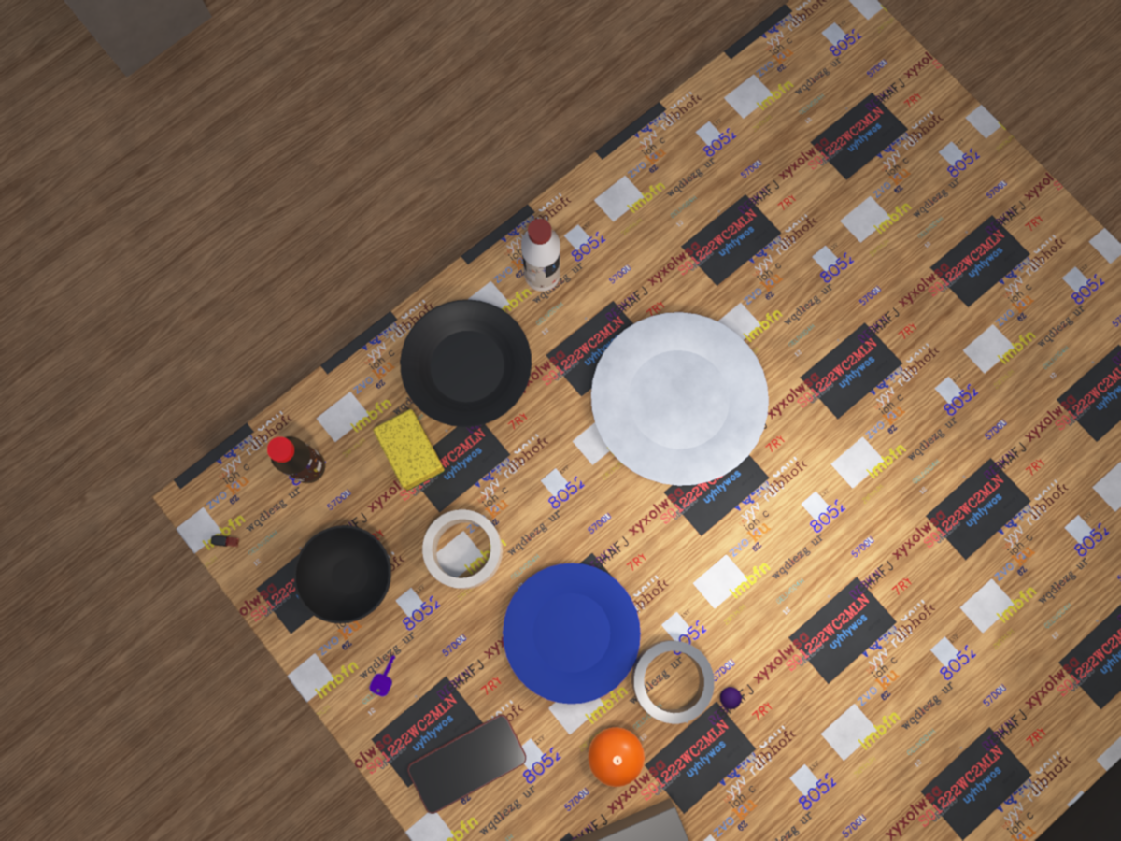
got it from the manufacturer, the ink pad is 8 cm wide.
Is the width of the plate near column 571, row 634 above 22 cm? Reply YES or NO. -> NO
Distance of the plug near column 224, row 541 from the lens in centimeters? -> 132 cm
